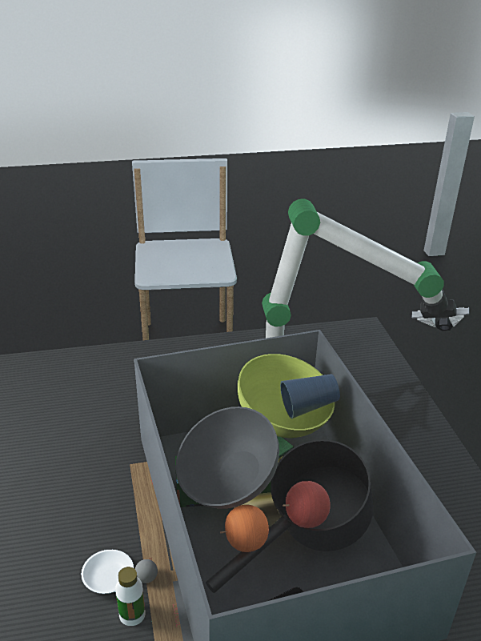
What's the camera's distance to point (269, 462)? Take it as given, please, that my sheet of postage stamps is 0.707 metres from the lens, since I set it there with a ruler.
1.145 metres
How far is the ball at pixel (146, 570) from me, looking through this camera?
1.152 metres
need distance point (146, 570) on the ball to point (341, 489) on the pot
0.375 metres
